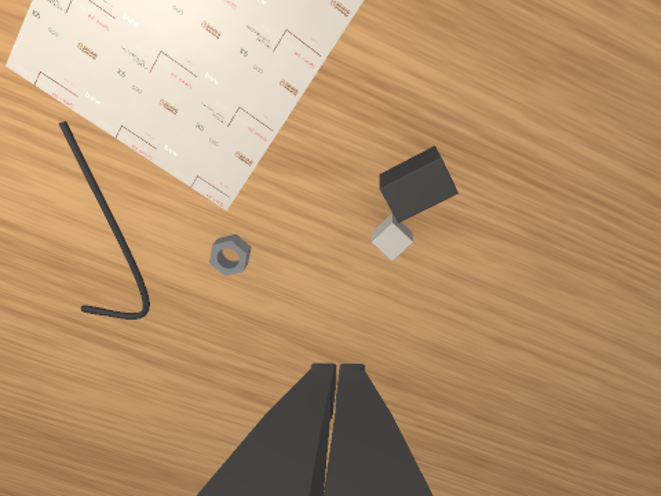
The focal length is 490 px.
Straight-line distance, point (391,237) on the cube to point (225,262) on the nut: 0.16 metres.
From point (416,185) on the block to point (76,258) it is 0.34 metres.
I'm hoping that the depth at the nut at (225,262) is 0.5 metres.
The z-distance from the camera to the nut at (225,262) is 0.47 metres.
